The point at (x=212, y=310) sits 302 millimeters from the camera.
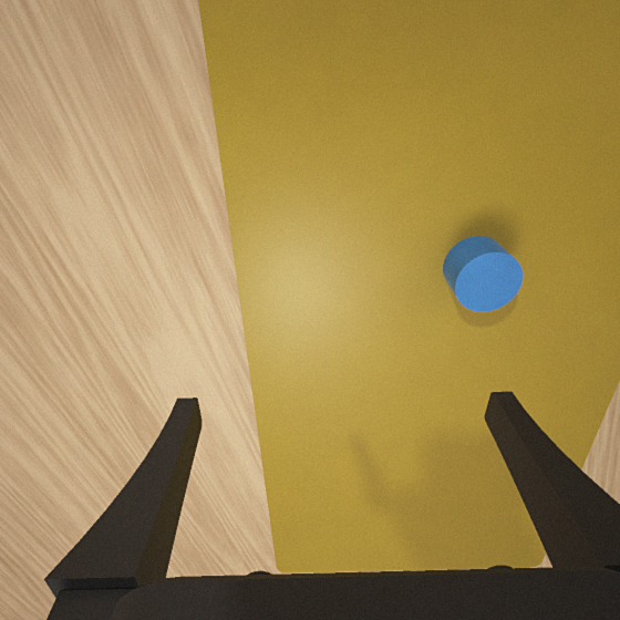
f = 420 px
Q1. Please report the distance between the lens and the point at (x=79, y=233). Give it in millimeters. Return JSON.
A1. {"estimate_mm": 273}

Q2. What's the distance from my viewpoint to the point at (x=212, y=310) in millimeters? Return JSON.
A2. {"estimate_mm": 302}

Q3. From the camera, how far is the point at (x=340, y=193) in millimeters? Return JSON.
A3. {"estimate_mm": 257}

